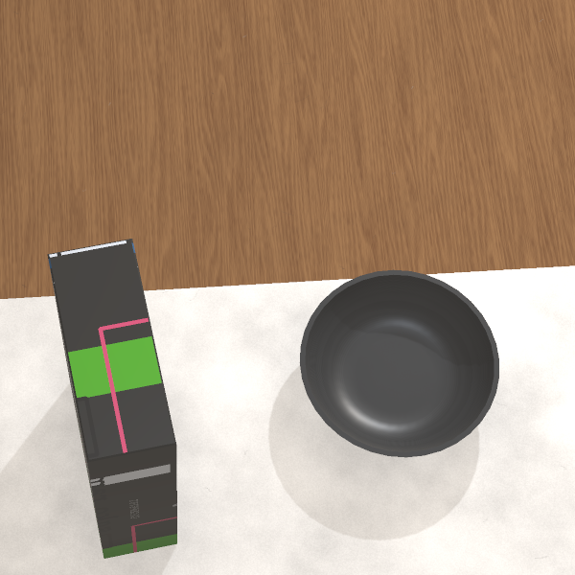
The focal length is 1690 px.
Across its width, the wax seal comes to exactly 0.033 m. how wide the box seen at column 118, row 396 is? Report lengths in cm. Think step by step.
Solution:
Depth ≈ 76.3 cm
Edges: (74, 406), (164, 389)
Size in the image = √((164 − 74)² + (406 − 389)²) = 92 px
Real size = depth × size in the image ÷ focal length = 76.3 × 92 ÷ 1690 = 4.2 cm
